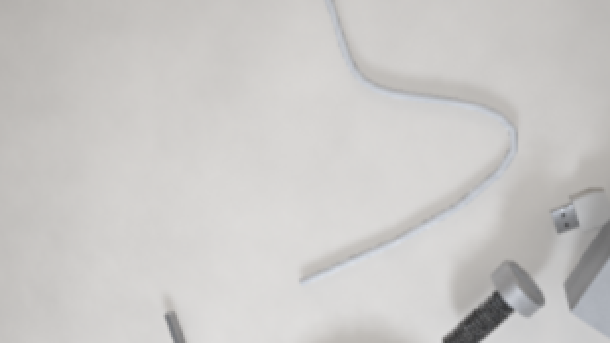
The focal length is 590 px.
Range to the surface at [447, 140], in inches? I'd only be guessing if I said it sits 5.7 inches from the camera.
11.6 inches
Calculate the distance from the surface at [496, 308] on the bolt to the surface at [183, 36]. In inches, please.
8.8 inches
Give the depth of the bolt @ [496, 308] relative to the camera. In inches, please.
11 inches
